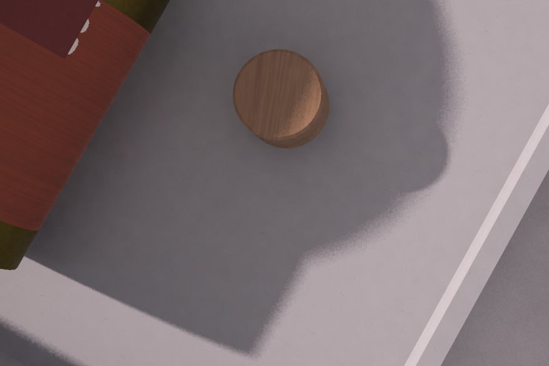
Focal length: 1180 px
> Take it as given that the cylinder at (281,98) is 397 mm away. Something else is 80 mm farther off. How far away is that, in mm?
477 mm
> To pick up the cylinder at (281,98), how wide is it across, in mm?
31 mm
